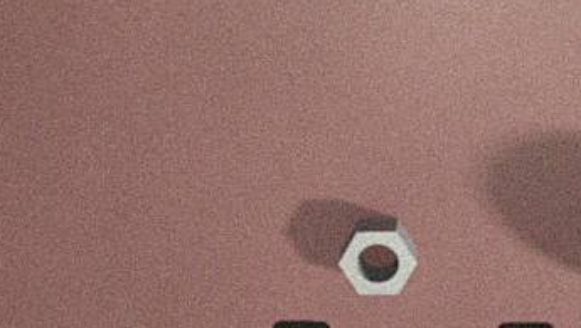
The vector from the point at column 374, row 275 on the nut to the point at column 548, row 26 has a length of 0.087 m.
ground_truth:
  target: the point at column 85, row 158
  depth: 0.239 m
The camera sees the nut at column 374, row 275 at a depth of 0.231 m.
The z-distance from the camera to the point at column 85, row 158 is 0.239 m.
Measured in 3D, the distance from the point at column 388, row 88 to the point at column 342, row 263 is 0.051 m.
